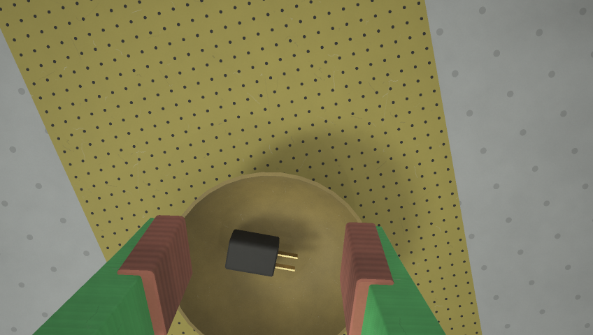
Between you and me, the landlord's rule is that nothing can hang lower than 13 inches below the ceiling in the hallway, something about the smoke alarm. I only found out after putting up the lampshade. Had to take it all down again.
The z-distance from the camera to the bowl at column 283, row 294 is 13.2 inches.
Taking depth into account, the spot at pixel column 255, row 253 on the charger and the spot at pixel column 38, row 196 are 8.4 inches apart.
